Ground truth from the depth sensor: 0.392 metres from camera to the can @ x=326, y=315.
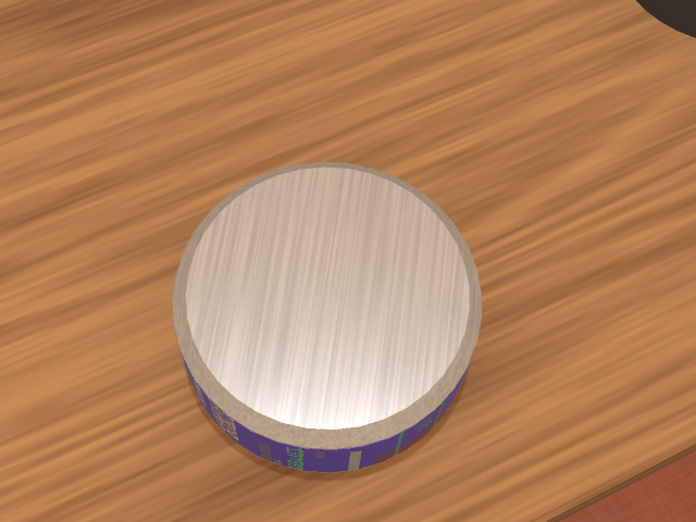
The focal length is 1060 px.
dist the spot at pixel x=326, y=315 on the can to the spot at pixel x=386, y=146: 0.116 metres.
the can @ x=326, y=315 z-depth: 0.392 metres.
